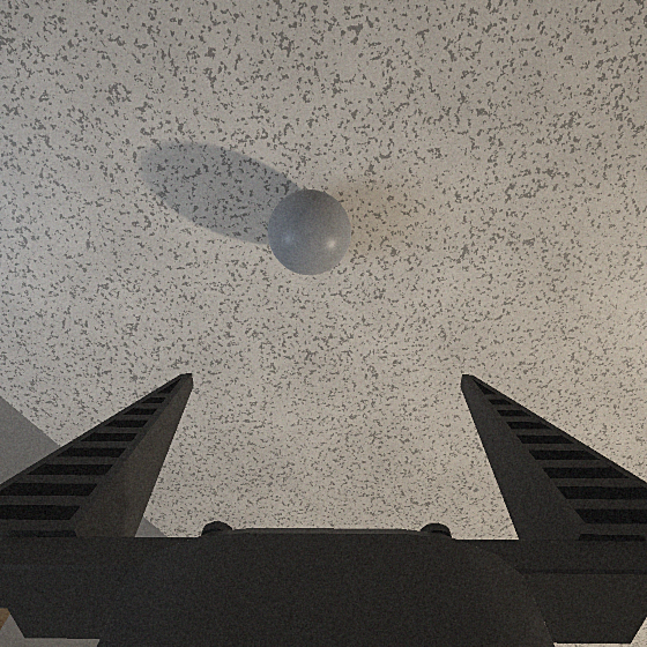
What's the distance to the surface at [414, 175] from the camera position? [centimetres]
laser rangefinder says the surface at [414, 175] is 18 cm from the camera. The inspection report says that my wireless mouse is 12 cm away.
18 cm.
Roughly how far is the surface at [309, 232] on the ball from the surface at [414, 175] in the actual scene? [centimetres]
Approximately 6.1 cm.
